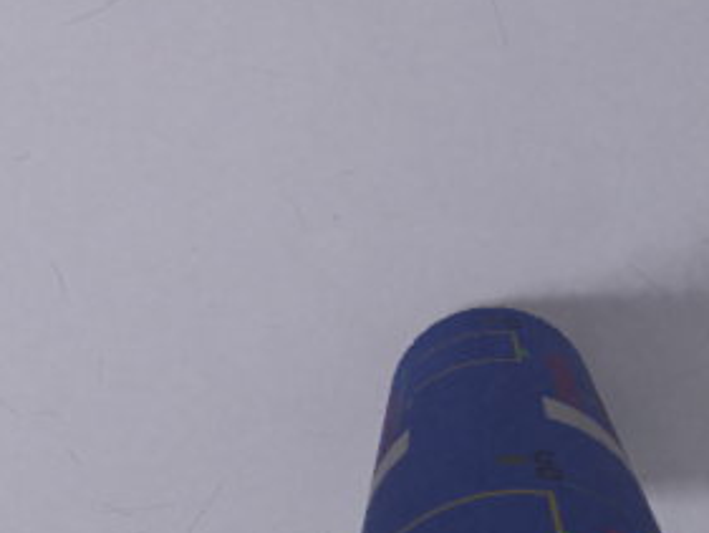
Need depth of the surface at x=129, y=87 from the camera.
Approx. 21.9 cm.
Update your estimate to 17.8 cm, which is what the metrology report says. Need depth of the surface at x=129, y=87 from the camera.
17.8 cm.
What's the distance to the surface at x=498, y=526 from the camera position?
Approx. 9 cm.
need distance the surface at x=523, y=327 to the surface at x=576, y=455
Approx. 5.6 cm.
